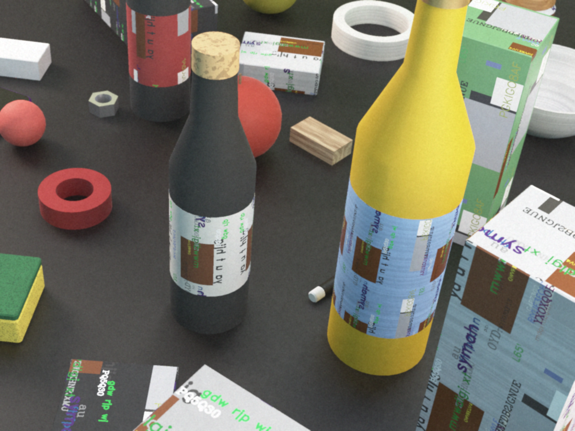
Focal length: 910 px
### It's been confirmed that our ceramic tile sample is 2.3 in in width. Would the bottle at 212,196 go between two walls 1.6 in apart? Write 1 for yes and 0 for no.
0

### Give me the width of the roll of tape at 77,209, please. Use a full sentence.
The physical width of the roll of tape at 77,209 comes out to 2.4 in.

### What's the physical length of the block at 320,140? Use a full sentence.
The true length of the block at 320,140, not its pixel size, is 2.3 in.

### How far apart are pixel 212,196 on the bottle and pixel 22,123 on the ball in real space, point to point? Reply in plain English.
Straight-line distance, pixel 212,196 on the bottle to pixel 22,123 on the ball: 11.8 in.

